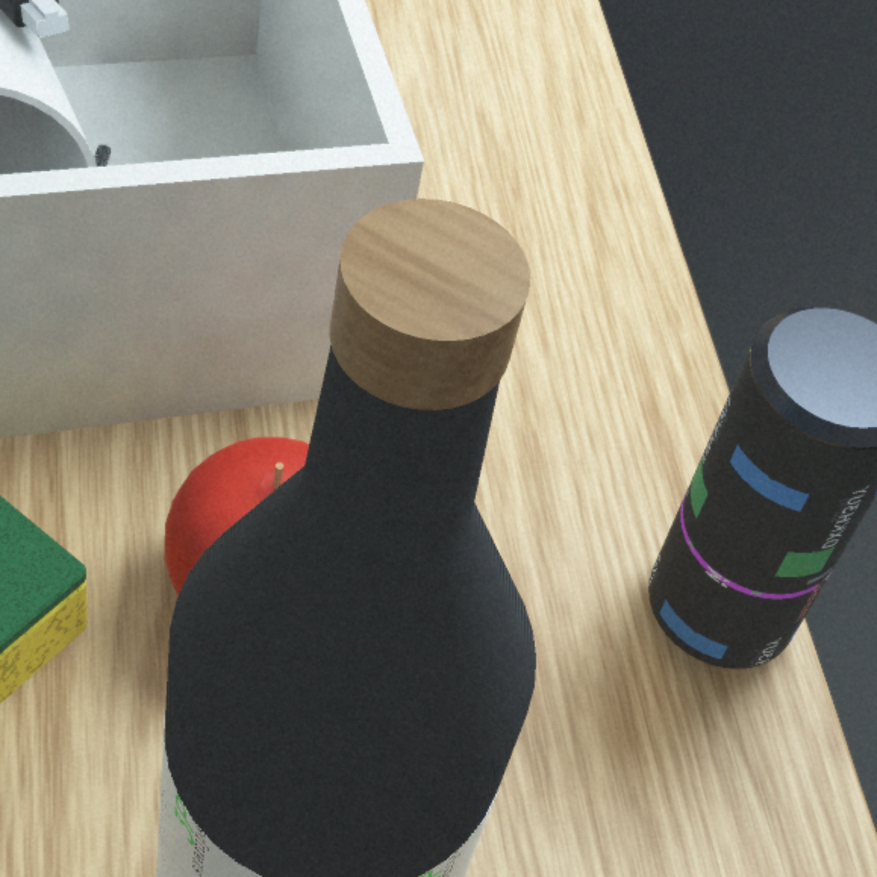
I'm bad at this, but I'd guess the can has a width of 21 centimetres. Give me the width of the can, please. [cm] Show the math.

Depth ~ 51.4 cm
Edge pixels: (707, 445), (853, 531)
Apparent size = sqrt((853 - 707)**2 + (531 - 445)**2) = 169 px
Focal length ~ 1680 px
Physical size = depth * apparent size / focal length = 51.4 * 169 / 1680 = 5.2 cm
